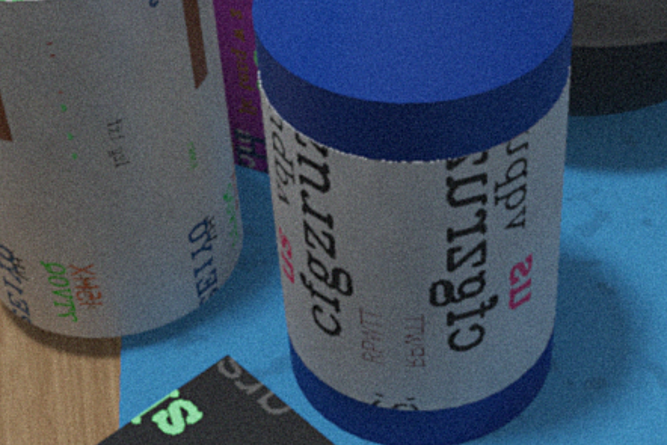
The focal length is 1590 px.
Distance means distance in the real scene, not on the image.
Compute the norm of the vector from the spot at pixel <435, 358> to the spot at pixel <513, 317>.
2.1 cm.
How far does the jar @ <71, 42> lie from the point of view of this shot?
35 cm.
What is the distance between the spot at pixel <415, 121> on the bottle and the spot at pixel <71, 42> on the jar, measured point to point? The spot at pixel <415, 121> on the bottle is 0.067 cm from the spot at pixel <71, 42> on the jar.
I think there's been a mix-up: it looks like 8.3 cm, not 0.067 cm.
